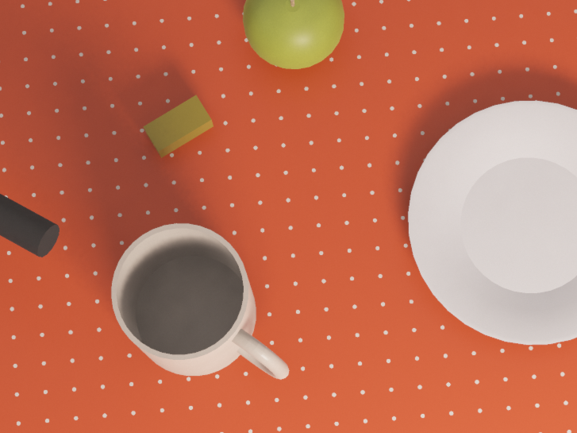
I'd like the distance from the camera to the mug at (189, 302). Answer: 1159 mm
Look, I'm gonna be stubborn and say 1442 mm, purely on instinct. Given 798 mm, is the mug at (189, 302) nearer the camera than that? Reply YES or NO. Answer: NO
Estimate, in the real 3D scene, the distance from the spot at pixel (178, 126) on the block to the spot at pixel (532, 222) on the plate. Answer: 241 mm
